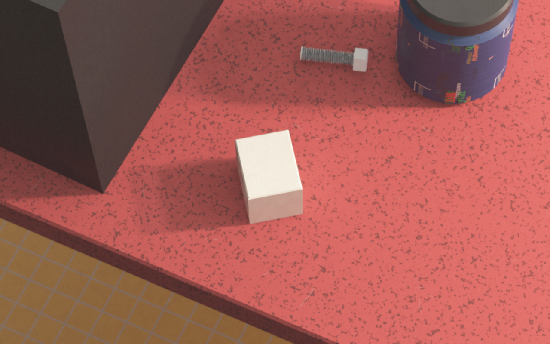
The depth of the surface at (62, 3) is 92.8 cm.
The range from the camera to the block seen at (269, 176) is 108.1 cm.
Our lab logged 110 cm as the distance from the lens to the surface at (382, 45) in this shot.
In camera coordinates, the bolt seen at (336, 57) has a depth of 108.5 cm.
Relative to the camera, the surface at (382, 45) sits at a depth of 110 cm.
